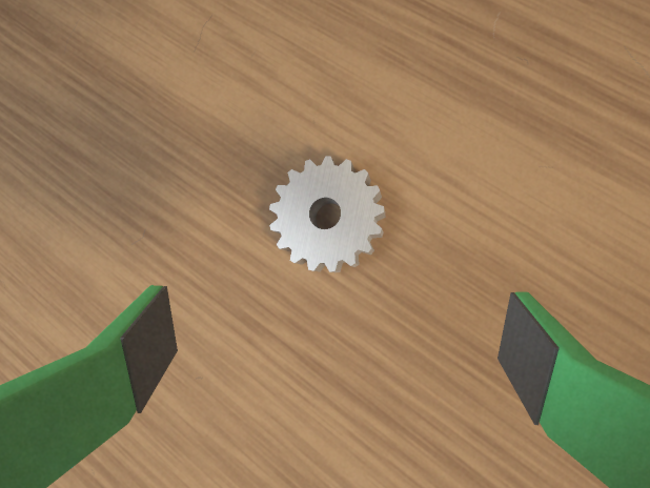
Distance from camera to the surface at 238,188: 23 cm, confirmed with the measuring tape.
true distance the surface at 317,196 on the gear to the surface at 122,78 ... 15.3 cm
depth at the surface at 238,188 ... 23 cm
